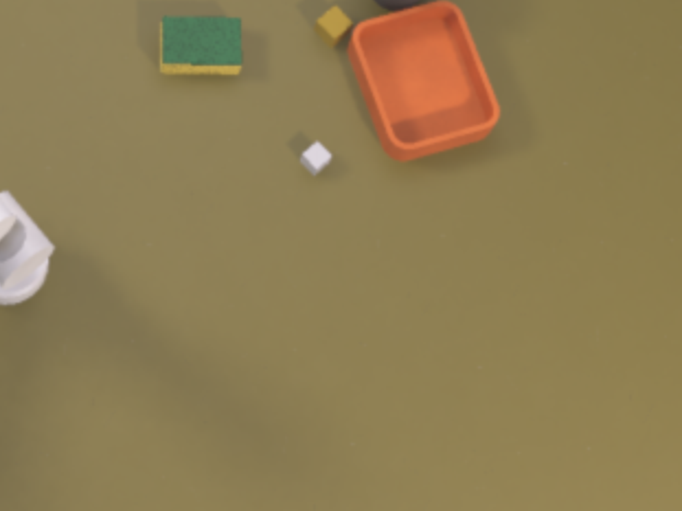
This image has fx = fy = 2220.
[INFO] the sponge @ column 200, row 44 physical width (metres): 0.06
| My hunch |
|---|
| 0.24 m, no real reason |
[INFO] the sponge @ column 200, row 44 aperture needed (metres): 0.06
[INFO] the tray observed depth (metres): 2.51
